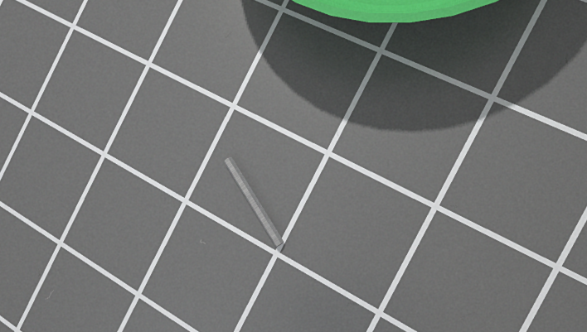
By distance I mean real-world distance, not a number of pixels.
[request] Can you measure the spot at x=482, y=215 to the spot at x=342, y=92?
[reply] 7 centimeters
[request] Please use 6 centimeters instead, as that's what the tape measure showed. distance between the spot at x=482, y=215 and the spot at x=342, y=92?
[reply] 6 centimeters
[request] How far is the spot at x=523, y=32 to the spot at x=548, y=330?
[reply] 9 centimeters
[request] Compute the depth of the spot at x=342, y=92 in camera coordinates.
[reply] 13 centimeters
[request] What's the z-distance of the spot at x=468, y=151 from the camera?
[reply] 12 centimeters
